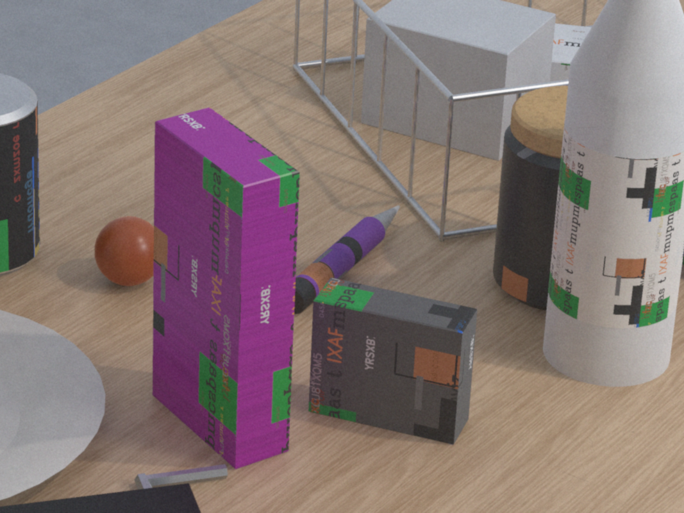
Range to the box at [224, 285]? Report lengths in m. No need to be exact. The depth is 1.4 m.
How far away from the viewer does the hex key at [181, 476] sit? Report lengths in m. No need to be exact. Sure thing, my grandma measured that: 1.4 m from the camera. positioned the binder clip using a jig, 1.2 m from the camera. 1.4 m, as you mentioned.
